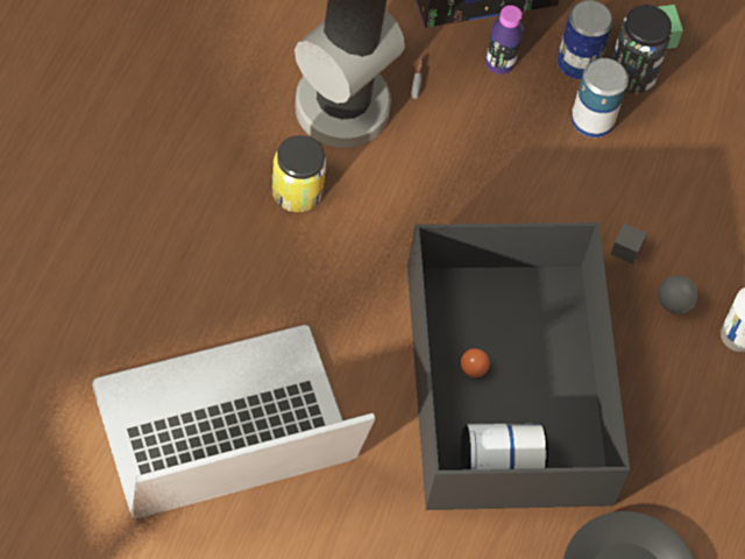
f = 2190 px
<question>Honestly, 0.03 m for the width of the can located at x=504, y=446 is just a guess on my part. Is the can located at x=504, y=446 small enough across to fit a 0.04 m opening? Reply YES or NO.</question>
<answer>NO</answer>
